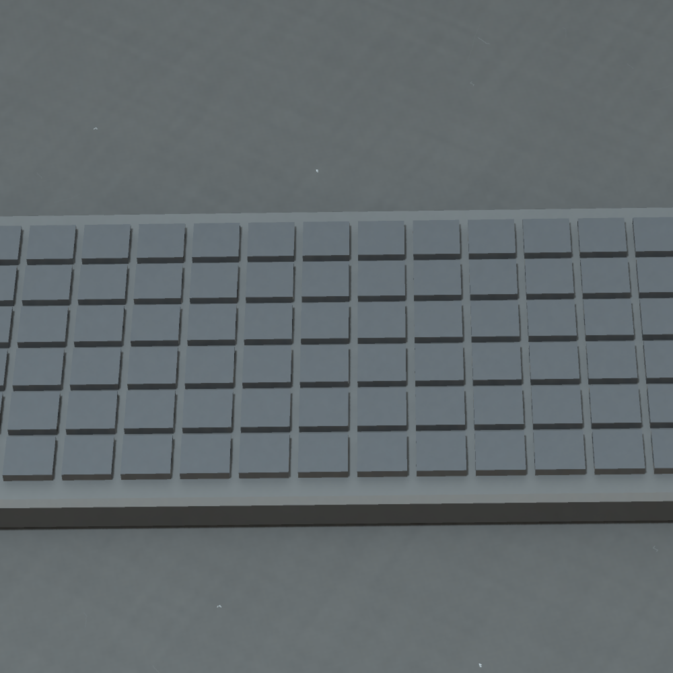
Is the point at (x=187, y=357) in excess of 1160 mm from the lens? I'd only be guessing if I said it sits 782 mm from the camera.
Nope

